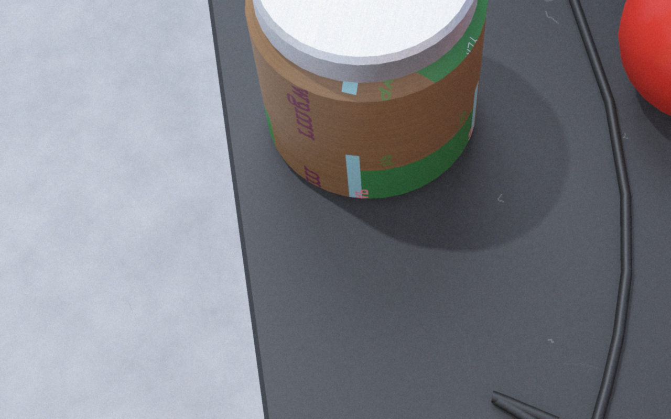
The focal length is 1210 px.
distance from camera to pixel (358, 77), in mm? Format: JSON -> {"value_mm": 405}
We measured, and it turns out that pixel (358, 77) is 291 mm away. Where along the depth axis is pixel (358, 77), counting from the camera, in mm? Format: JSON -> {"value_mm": 291}
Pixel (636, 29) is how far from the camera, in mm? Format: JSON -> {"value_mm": 331}
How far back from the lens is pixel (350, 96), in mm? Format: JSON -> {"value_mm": 296}
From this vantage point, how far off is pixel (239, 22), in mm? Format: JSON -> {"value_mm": 379}
